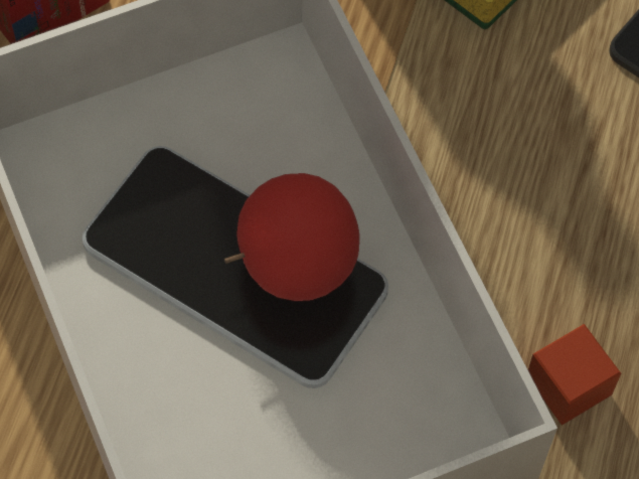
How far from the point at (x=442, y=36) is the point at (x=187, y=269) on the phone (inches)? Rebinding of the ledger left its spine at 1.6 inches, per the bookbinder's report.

8 inches

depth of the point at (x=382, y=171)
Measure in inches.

40 inches

